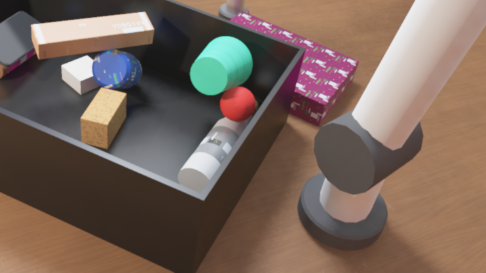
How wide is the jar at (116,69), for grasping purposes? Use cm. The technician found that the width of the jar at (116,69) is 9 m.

Roughly 9 centimeters. The 9 m figure must have the wrong number or unit.

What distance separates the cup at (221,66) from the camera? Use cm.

About 90.7 centimeters.

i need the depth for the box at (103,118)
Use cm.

Approximately 93.1 centimeters.

